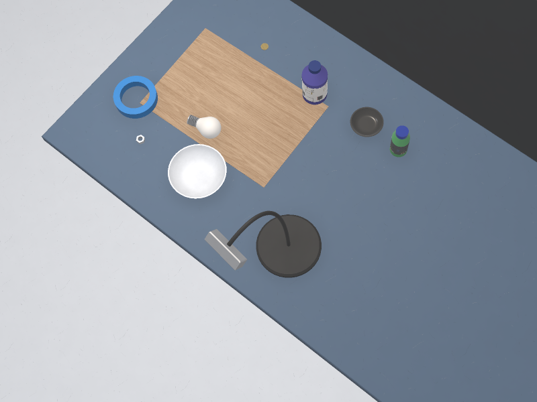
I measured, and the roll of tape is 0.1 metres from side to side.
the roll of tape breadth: 0.1 metres.
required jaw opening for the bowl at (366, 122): 0.07 metres.
